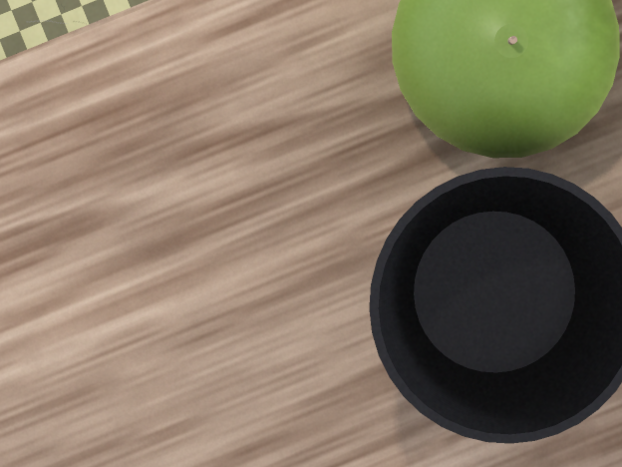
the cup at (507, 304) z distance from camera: 0.974 m
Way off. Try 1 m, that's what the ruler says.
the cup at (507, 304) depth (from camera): 1 m
